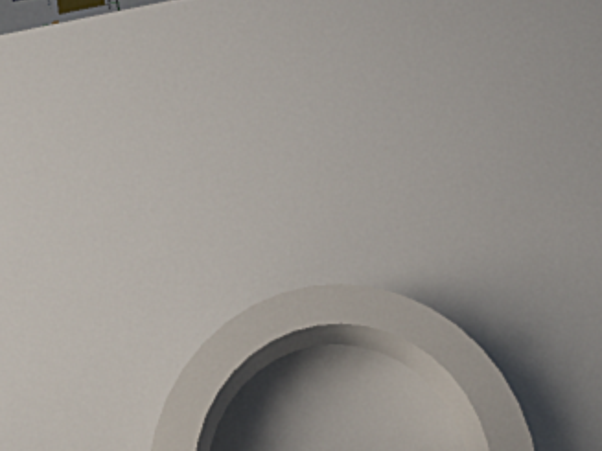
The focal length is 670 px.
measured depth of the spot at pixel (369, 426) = 0.197 metres
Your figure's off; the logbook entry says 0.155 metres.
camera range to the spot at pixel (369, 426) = 0.155 metres
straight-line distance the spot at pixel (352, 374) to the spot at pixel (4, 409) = 0.083 metres
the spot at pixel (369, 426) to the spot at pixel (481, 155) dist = 0.08 metres
